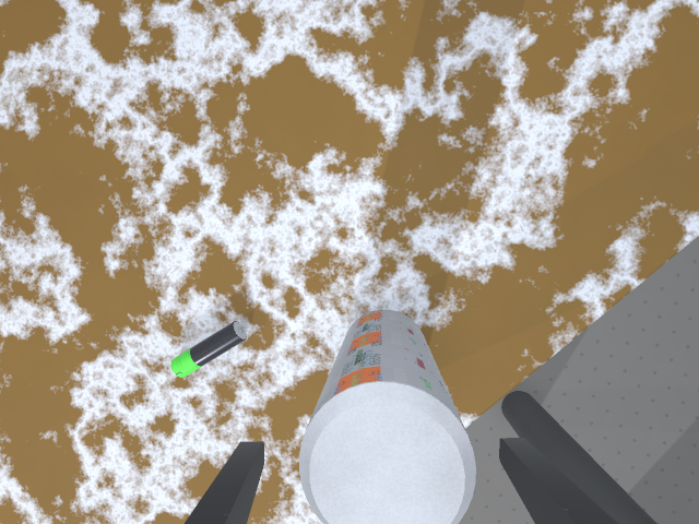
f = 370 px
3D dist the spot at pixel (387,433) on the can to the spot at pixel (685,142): 9.8 inches
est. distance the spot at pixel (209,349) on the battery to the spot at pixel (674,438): 48.4 inches
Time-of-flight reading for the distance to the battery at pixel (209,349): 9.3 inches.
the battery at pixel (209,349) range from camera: 9.3 inches
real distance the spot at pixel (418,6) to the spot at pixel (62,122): 9.8 inches
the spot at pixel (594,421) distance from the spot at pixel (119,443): 43.5 inches
